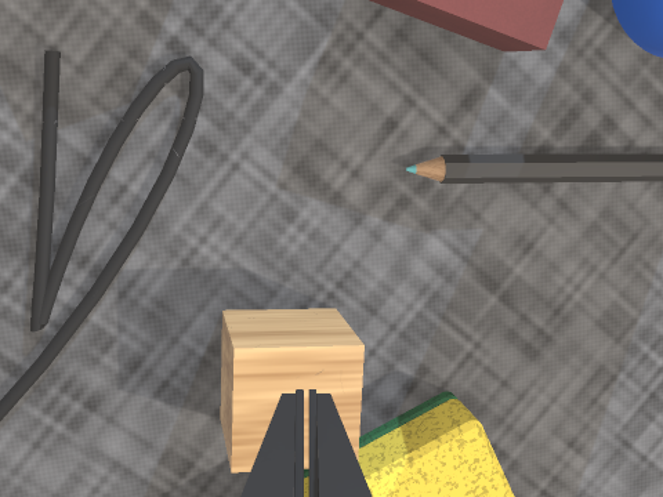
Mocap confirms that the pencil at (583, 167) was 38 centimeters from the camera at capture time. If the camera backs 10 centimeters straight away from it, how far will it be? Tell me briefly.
It works out to 48 centimeters.

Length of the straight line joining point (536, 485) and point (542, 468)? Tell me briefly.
Straight line: 1 centimeter.

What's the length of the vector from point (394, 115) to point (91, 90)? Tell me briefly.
I get 13.2 centimeters.

